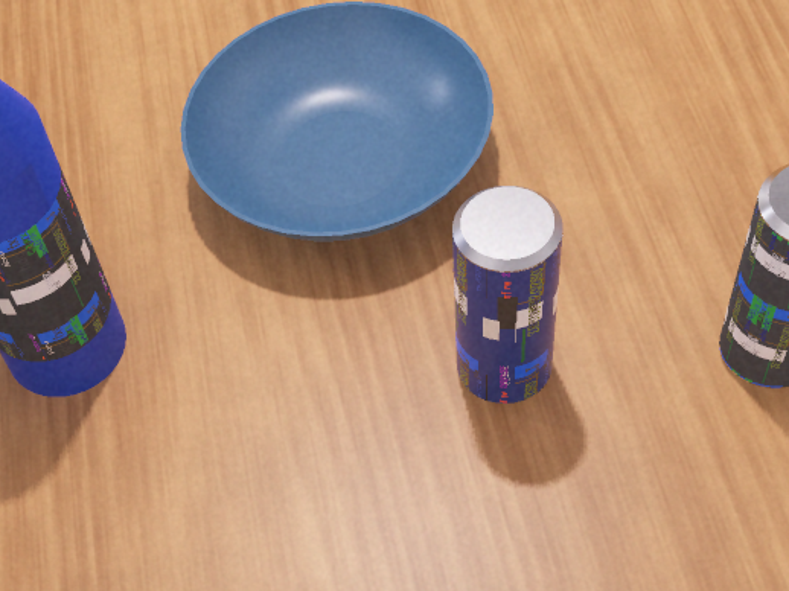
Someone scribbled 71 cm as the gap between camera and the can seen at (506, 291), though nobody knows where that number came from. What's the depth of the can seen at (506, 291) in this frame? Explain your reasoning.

Real span ≈ 5.0 cm
Opposite edges: (454, 294), (556, 294)
Span in the image = 556 − 454 = 102 px
Focal length ≈ 1320 px
Distance from the camera = focal length × real span ÷ span in the image = 1320 × 5.0 ÷ 102 = 64.7 cm
